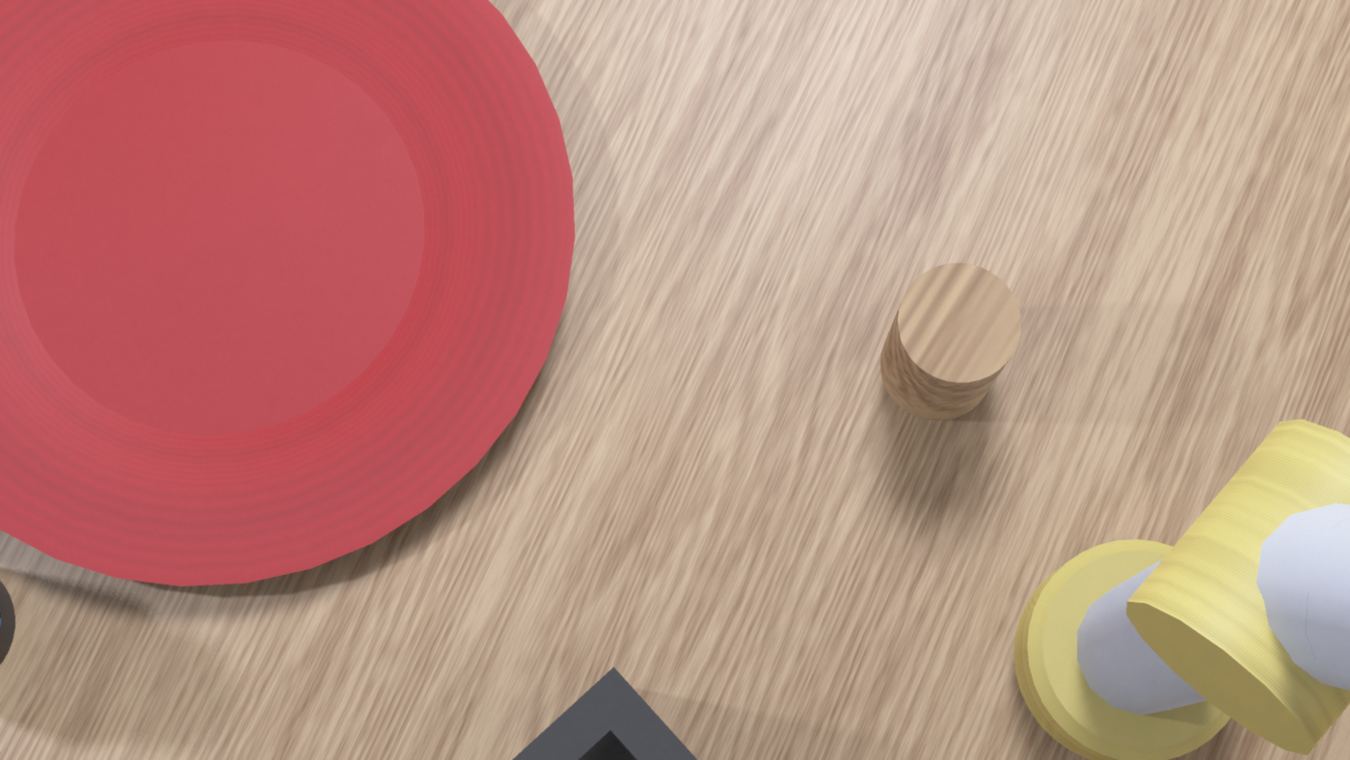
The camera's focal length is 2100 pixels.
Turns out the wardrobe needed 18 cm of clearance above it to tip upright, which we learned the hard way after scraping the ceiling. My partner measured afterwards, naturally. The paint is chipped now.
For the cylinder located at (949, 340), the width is 4 cm.
